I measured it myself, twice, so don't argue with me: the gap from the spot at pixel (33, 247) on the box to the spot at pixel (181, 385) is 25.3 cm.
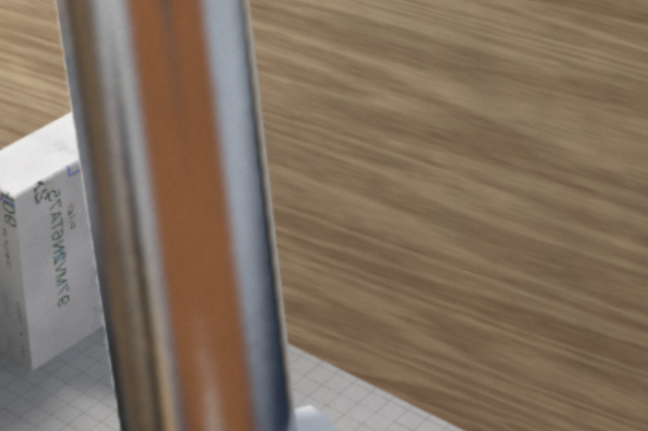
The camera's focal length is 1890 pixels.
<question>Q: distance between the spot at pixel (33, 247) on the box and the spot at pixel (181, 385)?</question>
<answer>25.3 cm</answer>
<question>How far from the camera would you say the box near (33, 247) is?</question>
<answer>approximately 71.5 cm</answer>
